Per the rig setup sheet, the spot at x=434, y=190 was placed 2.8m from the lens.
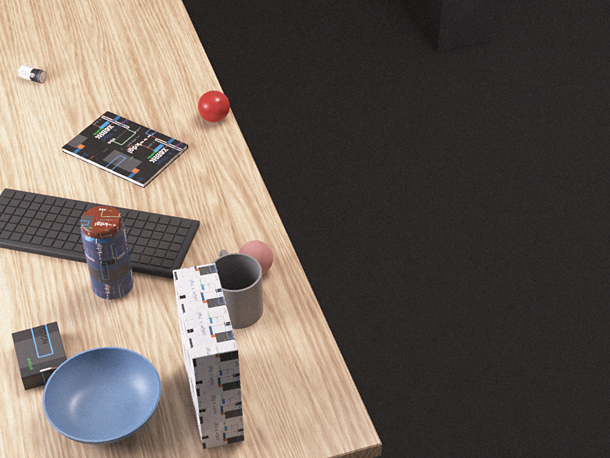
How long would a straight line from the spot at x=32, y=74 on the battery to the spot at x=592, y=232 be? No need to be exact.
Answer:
1.5m
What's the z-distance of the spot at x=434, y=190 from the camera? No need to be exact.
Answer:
2.8m
